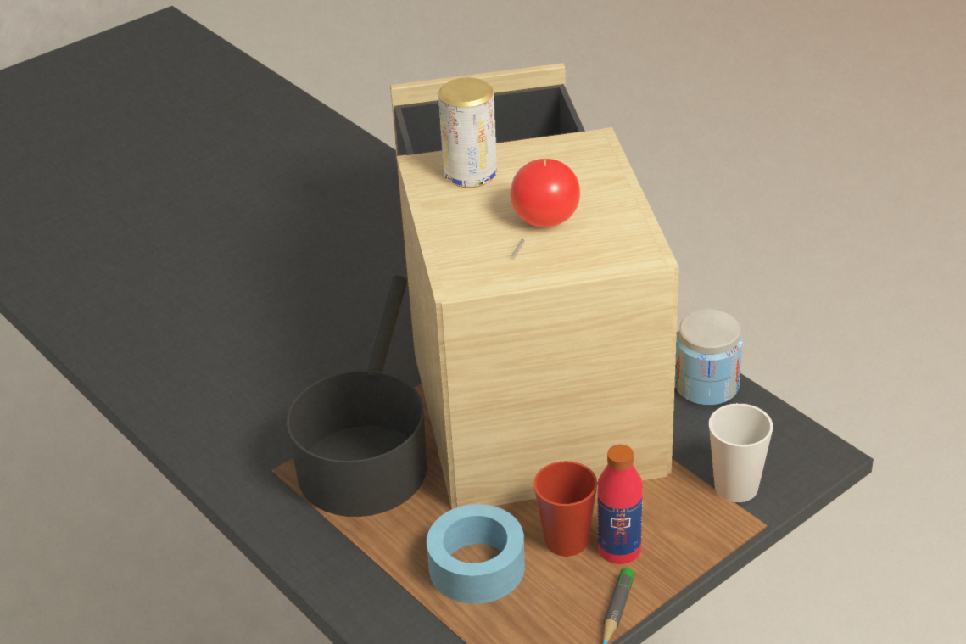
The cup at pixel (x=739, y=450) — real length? 0.12 metres.
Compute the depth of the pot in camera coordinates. 2.09 metres.
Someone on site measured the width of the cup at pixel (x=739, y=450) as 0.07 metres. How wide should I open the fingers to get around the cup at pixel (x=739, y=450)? 0.07 metres.
